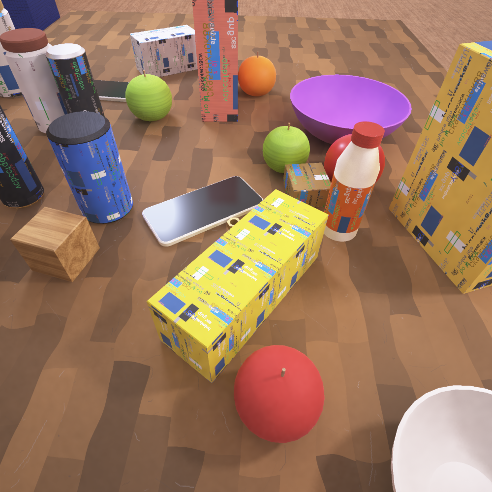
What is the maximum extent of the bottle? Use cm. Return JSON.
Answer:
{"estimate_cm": 14.4}
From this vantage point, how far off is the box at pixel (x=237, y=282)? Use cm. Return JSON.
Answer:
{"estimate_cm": 30}
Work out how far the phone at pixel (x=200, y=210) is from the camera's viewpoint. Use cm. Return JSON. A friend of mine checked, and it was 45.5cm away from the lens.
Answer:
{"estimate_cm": 45.5}
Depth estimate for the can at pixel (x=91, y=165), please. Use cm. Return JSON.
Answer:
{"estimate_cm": 38}
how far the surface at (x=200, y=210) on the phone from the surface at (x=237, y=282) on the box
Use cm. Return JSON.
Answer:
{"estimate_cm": 18.1}
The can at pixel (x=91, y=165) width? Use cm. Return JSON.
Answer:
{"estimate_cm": 6.5}
